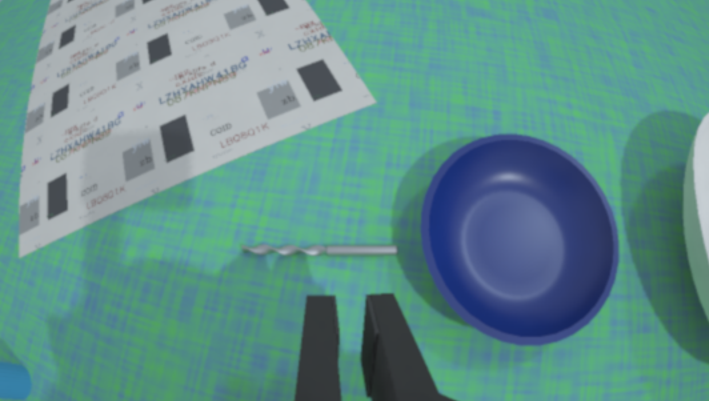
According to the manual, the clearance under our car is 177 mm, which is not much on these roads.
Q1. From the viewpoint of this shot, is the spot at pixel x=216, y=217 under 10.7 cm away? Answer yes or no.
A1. No

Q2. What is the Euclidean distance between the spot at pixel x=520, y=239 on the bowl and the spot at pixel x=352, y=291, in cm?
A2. 7.1 cm

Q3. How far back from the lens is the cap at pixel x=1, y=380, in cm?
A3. 10.5 cm

